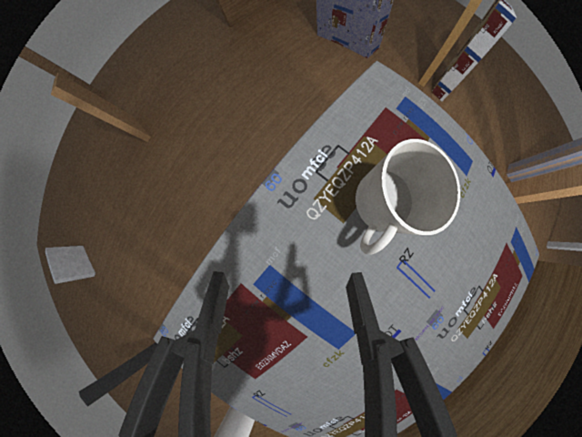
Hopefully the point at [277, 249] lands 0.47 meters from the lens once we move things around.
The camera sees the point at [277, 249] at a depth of 0.273 meters.
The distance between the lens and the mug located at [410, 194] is 0.249 meters.
